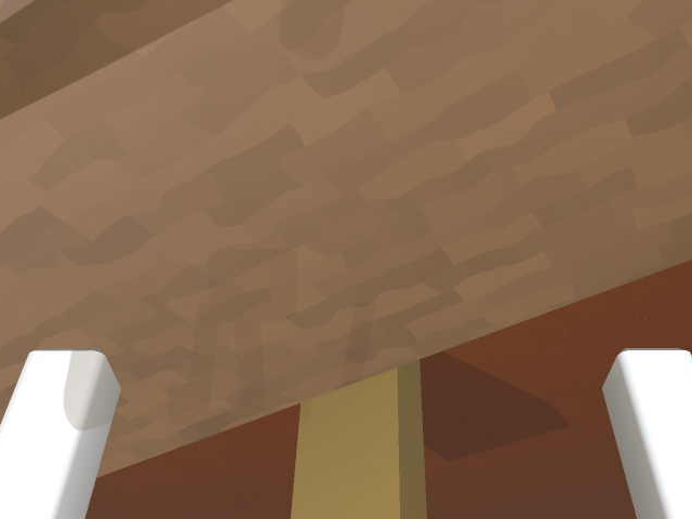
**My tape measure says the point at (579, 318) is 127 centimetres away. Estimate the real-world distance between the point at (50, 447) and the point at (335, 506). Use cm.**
It comes to 115.2 centimetres.

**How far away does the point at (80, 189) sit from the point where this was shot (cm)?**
40.2 centimetres from the camera.

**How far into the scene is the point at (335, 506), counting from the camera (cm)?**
The camera is 115.9 centimetres from the point at (335, 506).

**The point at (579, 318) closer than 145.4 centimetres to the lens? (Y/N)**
Y.

